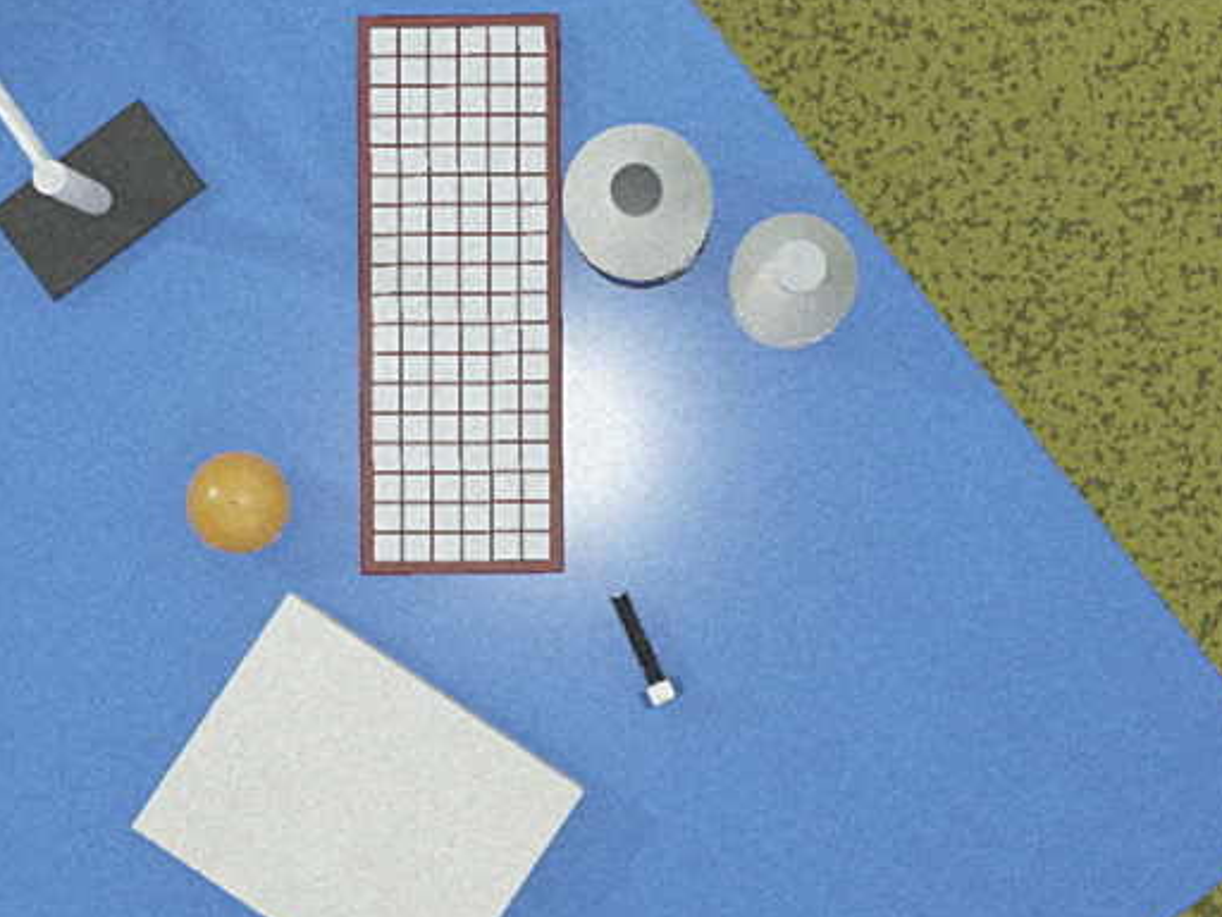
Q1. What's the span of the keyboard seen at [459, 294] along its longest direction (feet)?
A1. 1.2

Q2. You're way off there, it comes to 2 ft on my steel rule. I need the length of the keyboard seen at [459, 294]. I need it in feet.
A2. 2

